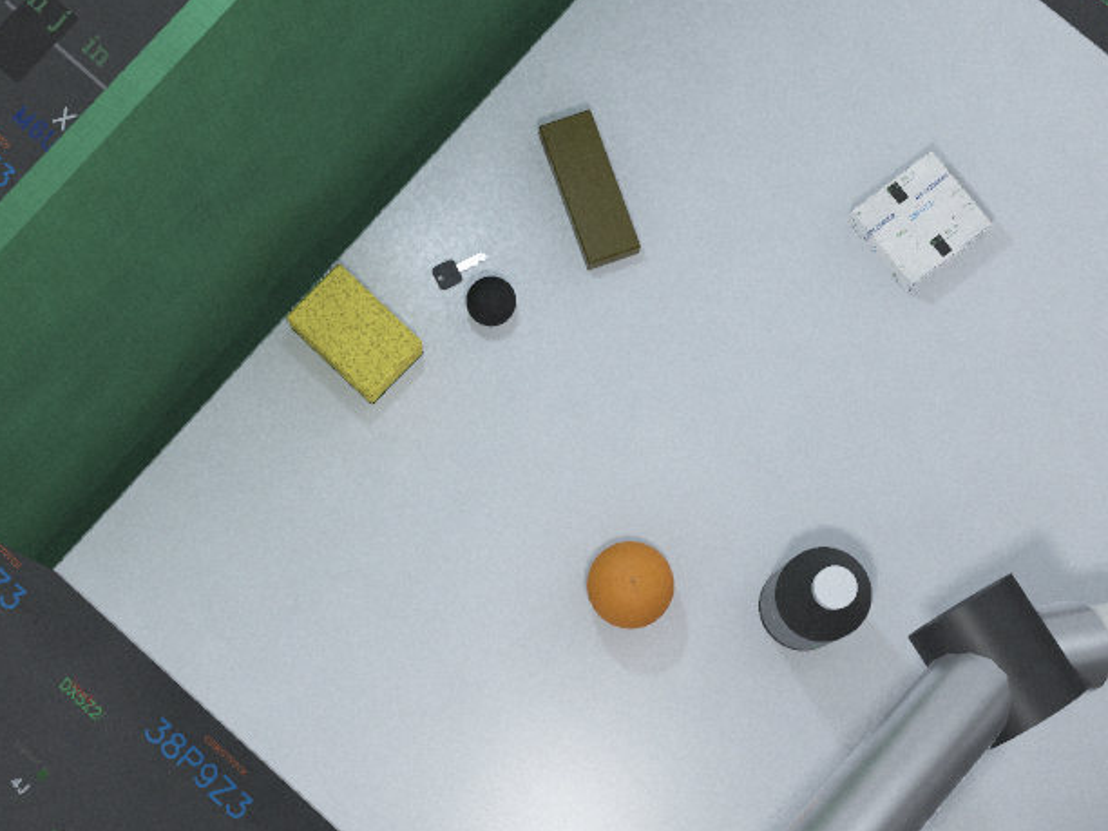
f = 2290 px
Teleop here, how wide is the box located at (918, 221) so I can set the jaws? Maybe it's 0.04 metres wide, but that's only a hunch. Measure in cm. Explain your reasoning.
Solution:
Depth ≈ 179.6 cm
Endpoints: (875, 254), (961, 188)
Size in the image = √((961 - 875)² + (254 - 188)²) = 108 px
Physical size = depth × size in the image / focal length = 179.6 × 108 / 2290 = 8.5 cm
